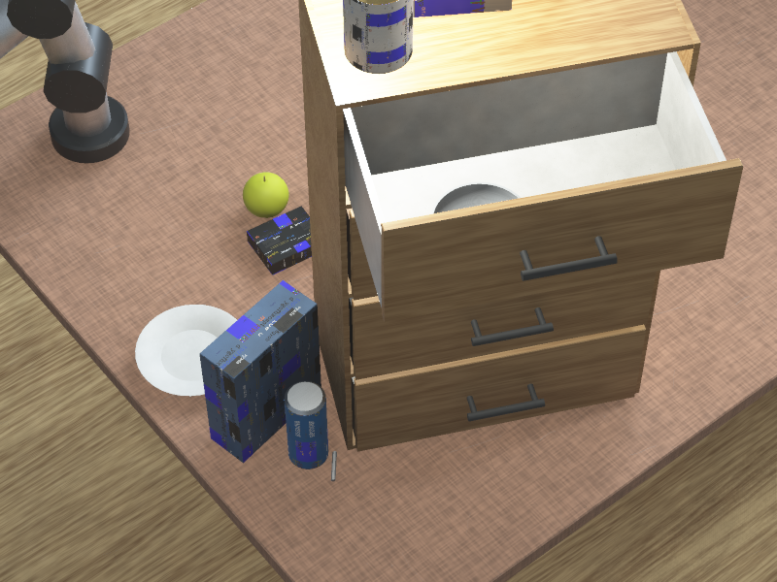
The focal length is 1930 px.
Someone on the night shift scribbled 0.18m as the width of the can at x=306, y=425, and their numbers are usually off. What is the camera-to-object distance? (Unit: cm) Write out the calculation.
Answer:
True size: about 5.1 cm
Endpoints: (286, 426), (326, 424)
Apparent size = sqrt((326 - 286)^2 + (426 - 424)^2) = 40 px
Depth = focal length * true size / apparent size = 1930 * 5.1 / 40 = 246.1 cm
